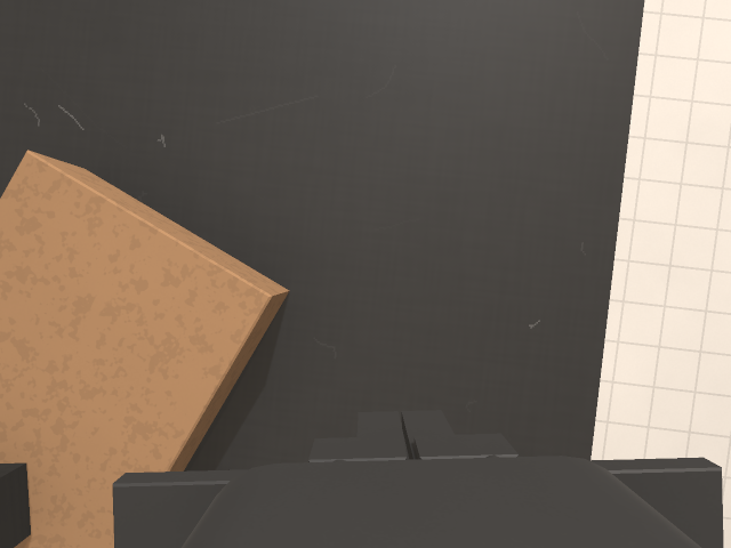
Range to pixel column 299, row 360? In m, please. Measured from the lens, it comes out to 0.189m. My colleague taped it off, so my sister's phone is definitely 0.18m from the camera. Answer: 0.189
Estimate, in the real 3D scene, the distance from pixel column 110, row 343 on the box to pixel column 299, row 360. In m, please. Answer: 0.074
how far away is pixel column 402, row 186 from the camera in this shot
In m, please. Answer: 0.186
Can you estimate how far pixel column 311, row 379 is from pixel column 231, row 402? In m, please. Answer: 0.038
